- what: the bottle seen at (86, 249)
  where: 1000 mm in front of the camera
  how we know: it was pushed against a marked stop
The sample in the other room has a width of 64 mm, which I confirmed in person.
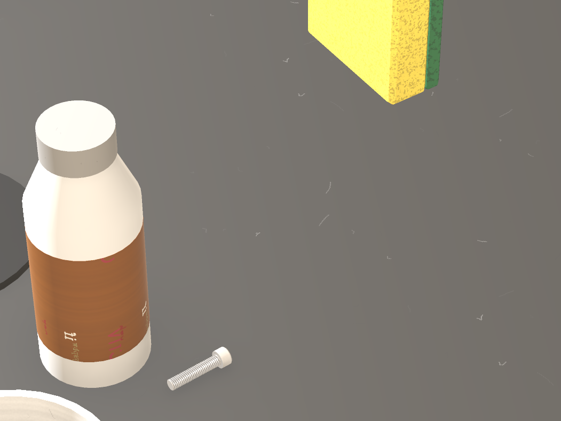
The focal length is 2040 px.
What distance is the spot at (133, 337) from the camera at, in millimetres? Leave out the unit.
1055

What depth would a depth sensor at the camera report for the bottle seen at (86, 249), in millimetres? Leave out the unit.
1000

